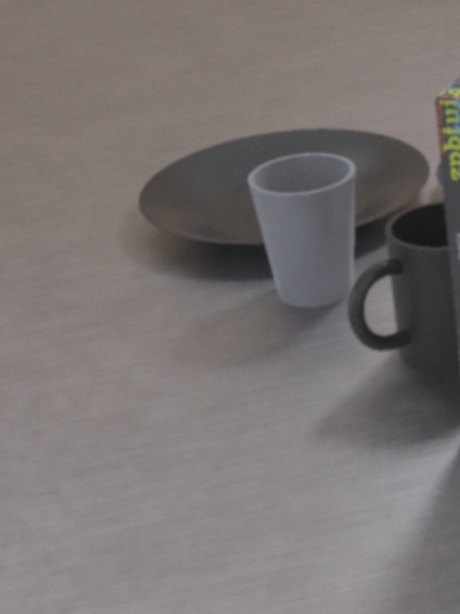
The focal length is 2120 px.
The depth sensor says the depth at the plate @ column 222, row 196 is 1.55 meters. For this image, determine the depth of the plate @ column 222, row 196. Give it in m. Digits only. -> 1.55
